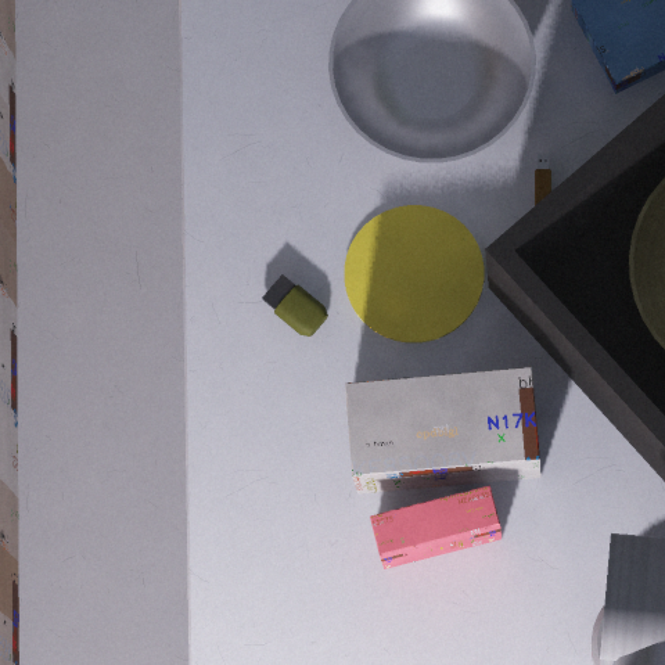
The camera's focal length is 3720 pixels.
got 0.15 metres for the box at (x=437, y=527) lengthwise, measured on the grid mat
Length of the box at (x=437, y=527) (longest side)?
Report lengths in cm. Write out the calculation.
True span ≈ 15.0 cm (as stated)
No estimate is needed, so the answer is 15.0 cm.
